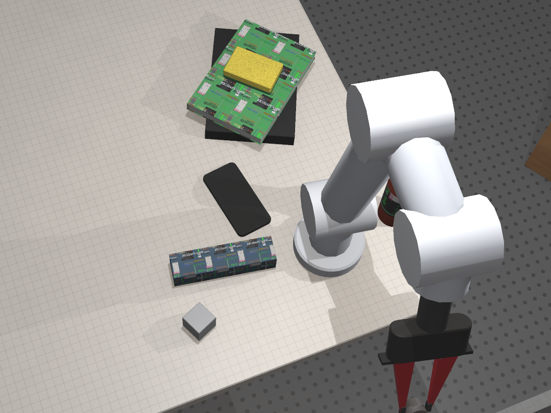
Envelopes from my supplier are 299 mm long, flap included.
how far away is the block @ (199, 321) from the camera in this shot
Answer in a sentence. The block @ (199, 321) sits about 1596 mm away.
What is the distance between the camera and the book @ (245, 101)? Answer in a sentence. I'd estimate 1798 mm.
